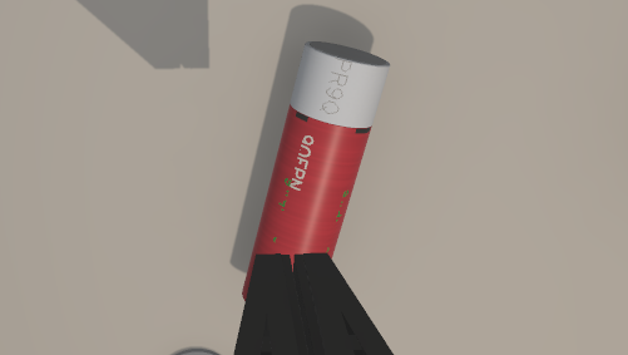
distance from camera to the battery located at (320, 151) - 0.168 m
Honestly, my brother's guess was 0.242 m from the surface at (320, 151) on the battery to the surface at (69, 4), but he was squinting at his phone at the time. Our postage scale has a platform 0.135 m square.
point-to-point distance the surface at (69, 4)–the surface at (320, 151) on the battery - 0.071 m
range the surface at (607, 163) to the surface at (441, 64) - 0.056 m
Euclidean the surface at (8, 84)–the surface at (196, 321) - 0.085 m
